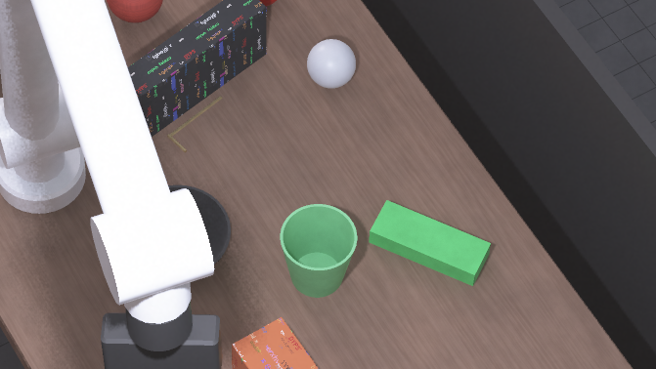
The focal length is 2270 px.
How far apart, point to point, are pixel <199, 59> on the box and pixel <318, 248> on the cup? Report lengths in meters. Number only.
0.25
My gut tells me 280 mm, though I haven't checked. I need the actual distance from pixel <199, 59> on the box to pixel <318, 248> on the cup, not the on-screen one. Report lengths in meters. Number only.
0.25
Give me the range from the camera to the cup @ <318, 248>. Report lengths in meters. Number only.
2.51
